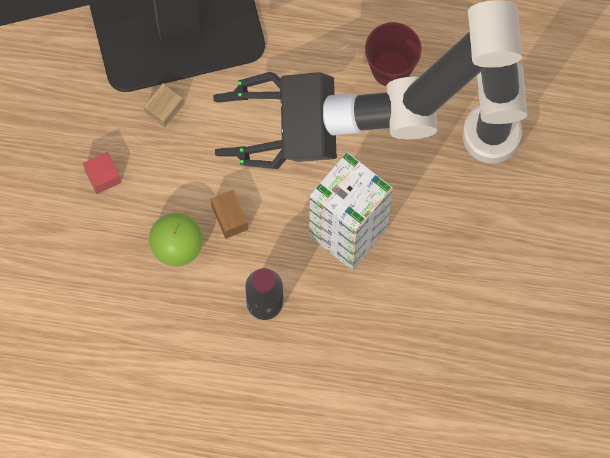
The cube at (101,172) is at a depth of 361 centimeters.
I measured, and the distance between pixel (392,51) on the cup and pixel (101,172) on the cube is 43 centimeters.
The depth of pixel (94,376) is 357 centimeters.
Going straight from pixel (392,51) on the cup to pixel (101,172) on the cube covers 43 centimeters.
